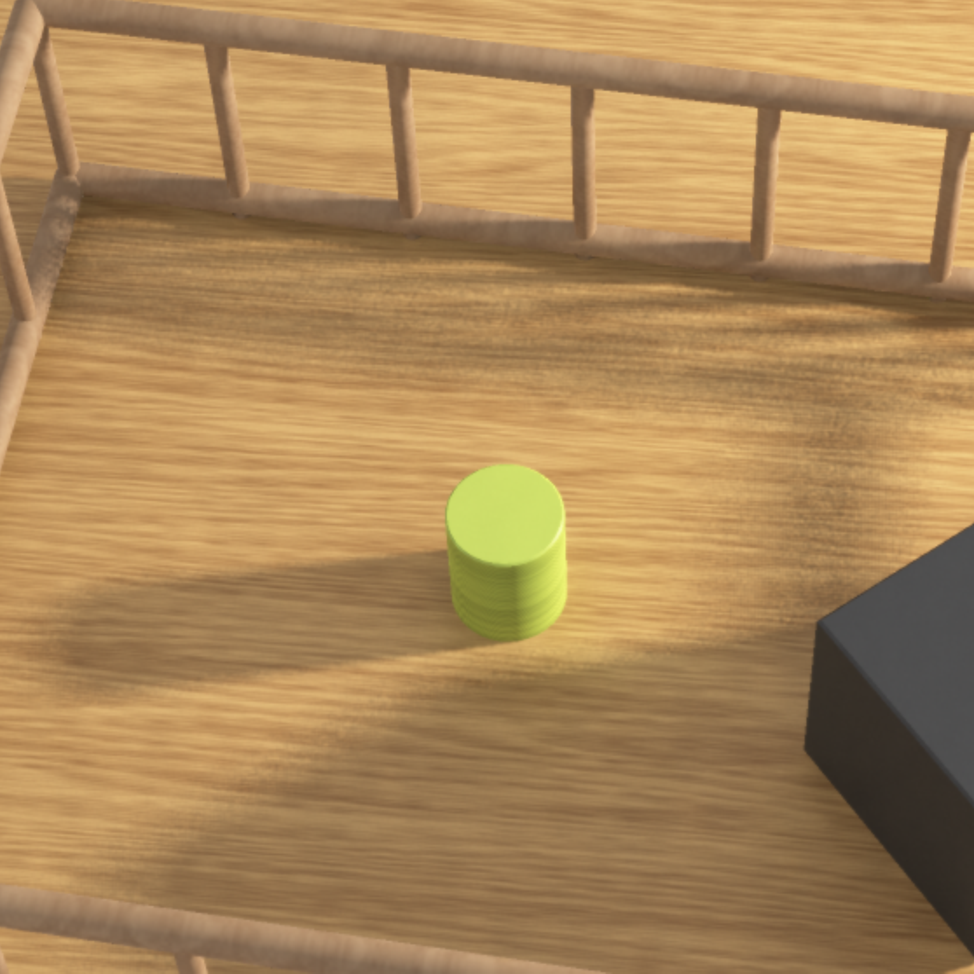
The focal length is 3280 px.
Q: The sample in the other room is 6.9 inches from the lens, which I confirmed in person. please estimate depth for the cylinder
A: 31.5 inches
